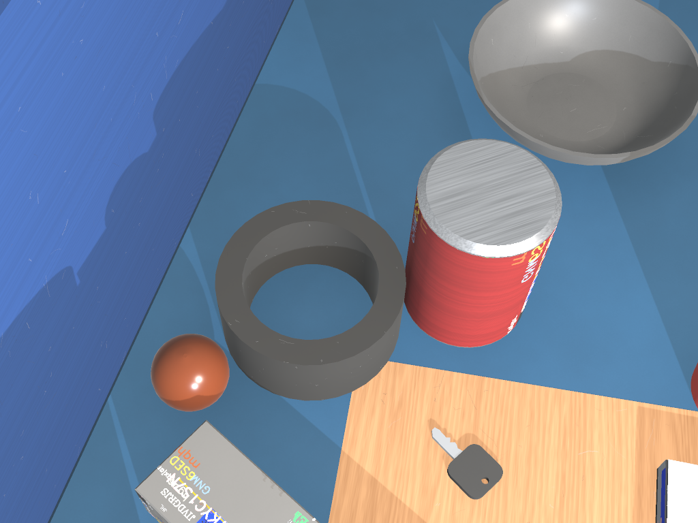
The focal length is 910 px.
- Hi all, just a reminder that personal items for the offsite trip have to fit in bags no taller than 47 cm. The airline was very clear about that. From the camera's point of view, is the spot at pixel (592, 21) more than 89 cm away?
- no
